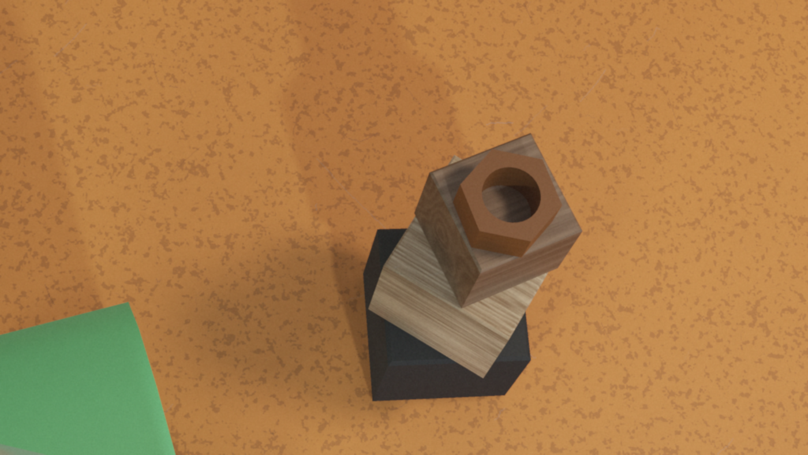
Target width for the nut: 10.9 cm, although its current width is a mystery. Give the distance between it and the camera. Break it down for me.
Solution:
True span ≈ 3.2 cm
Edge pixels: (470, 244), (542, 160)
Apparent span = √((542 − 470)² + (244 − 160)²) = 111 px
Focal length ≈ 1540 px
Depth = focal length × true span / apparent span = 1540 × 3.2 / 111 = 44.4 cm
